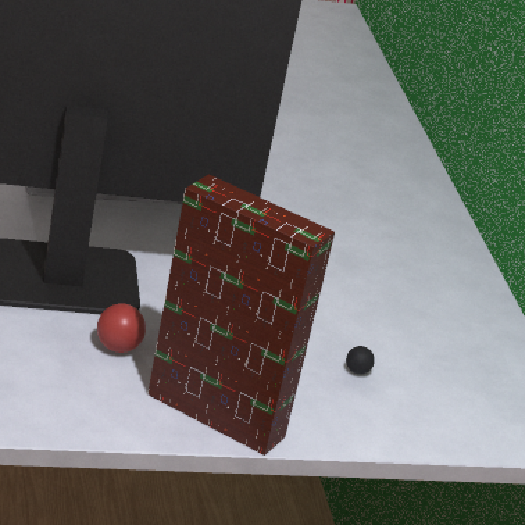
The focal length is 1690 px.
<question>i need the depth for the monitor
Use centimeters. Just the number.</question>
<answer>227</answer>
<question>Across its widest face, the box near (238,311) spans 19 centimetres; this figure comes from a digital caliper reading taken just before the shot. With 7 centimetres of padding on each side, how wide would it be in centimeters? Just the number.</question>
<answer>33</answer>
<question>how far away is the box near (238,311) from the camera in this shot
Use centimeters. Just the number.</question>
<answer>207</answer>
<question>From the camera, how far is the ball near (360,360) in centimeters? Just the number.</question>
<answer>231</answer>
